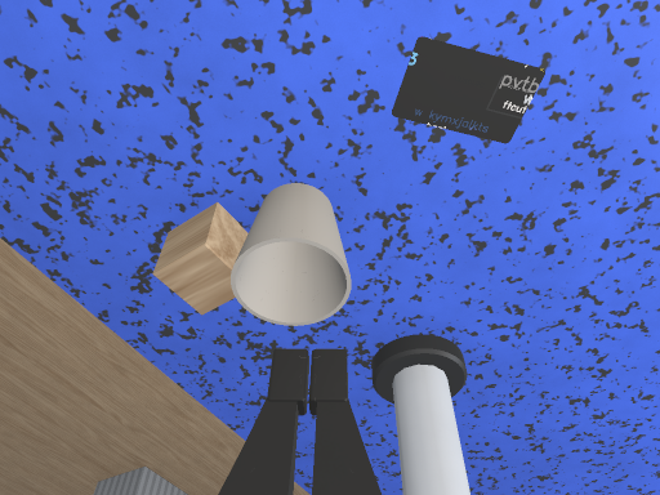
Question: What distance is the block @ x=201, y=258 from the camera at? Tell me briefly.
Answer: Approximately 372 millimeters.

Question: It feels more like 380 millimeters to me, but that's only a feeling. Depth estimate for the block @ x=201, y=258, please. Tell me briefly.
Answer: Close to 372 millimeters.

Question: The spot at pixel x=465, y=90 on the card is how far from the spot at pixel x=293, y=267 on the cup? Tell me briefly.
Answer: 174 millimeters

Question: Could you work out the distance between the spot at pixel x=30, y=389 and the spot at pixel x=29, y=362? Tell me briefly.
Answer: Approximately 140 millimeters.

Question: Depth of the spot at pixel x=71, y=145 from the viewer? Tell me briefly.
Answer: I'd estimate 374 millimeters.

